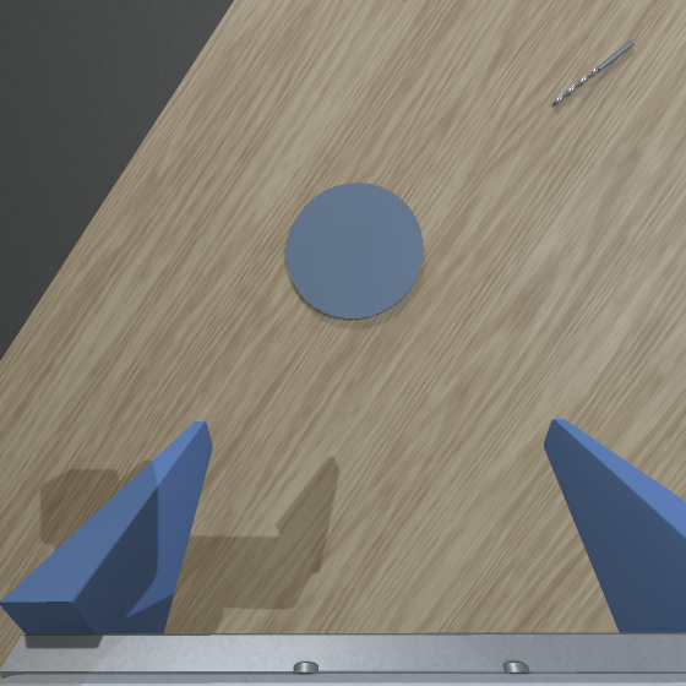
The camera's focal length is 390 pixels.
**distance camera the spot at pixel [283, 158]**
Roughly 291 millimetres.

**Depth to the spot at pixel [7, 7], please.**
Roughly 1446 millimetres.

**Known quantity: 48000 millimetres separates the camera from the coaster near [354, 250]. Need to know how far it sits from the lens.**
That 48000 millimetres doesn't fit this picture. I'd estimate 275 millimetres.

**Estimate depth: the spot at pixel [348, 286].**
Roughly 275 millimetres.

